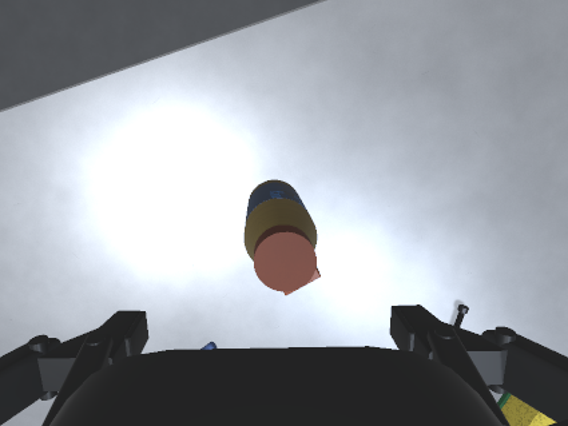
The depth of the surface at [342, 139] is 0.293 meters.
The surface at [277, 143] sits 0.29 meters from the camera.
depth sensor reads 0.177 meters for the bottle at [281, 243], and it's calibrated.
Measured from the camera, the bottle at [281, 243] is 0.177 meters away.
